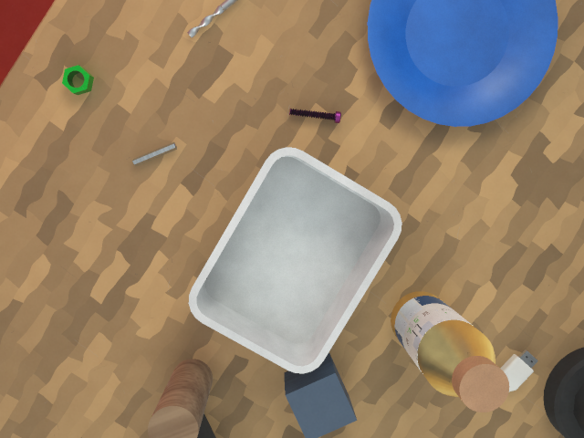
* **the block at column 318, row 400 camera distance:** 393 millimeters
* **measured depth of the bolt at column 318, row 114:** 406 millimeters
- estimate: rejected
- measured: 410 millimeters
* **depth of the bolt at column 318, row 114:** 410 millimeters
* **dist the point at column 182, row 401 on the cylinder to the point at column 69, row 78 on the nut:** 263 millimeters
